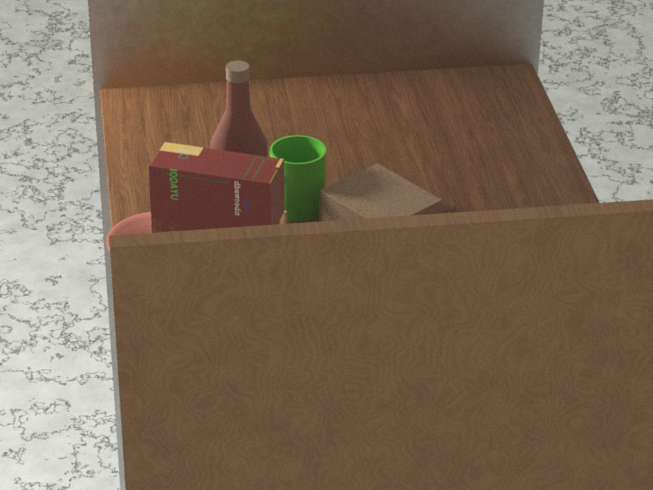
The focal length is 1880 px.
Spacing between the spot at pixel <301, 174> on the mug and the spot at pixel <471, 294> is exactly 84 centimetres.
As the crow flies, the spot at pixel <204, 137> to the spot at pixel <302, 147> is 24 centimetres.
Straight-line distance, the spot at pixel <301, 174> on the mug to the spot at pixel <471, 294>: 84 centimetres.
